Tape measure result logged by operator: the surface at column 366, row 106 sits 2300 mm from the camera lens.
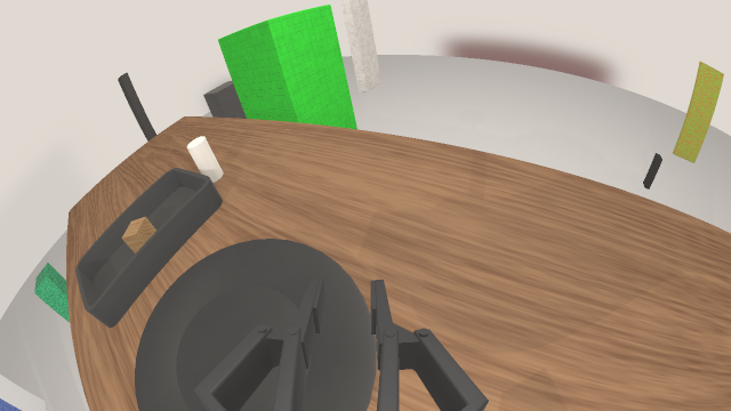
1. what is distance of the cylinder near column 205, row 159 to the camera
332 mm
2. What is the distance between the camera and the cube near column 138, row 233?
251 mm
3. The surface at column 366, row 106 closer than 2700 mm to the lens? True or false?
True
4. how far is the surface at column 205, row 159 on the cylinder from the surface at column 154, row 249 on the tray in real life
147 mm
